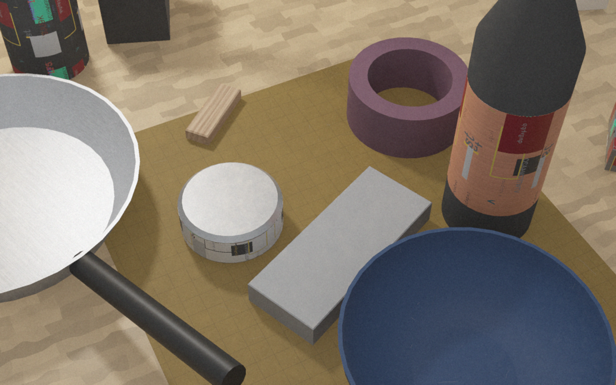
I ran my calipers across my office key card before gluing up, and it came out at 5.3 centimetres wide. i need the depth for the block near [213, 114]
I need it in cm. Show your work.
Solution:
Real size ≈ 2.5 cm
Endpoints: (202, 106), (224, 121)
Apparent size = √((224 - 202)² + (121 - 106)²) = 27 px
Focal length ≈ 890 px
Distance from the camera = focal length × real size / apparent size = 890 × 2.5 / 27 = 82.4 cm
